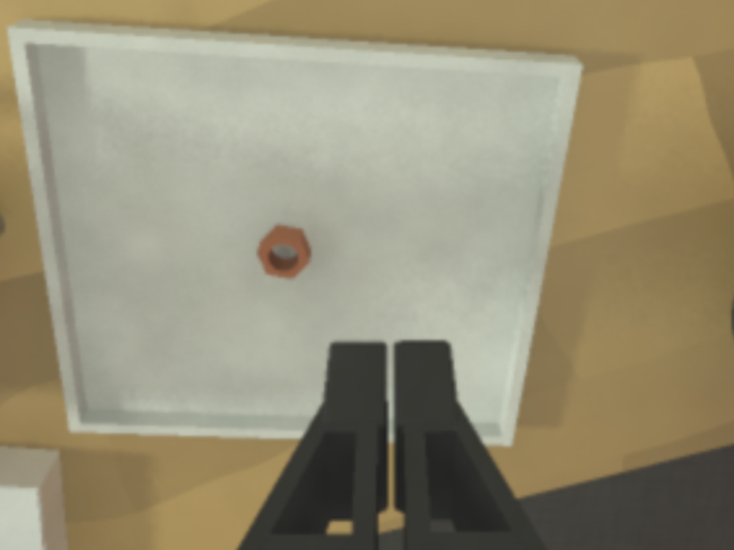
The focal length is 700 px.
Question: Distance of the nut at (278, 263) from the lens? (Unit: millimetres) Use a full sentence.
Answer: Measured from the camera, the nut at (278, 263) is 253 mm away.

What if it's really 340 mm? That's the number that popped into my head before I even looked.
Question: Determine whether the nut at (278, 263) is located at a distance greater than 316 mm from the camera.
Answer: no

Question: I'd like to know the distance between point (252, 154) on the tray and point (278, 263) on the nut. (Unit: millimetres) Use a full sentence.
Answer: The direct distance between point (252, 154) on the tray and point (278, 263) on the nut works out to 41 mm.

